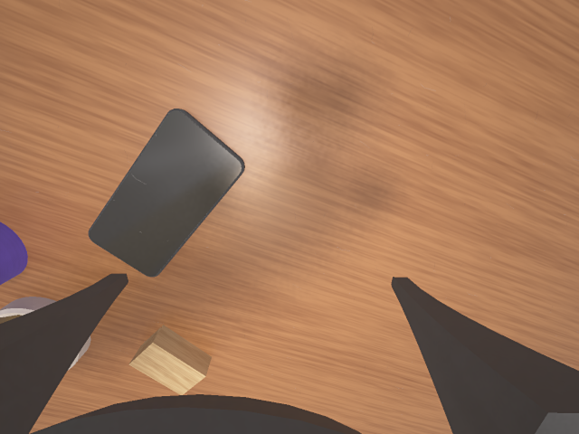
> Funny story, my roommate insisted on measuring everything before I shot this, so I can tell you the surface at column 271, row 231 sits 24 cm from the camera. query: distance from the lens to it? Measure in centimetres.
24 cm
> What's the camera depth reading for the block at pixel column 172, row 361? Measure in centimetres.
26.4 cm
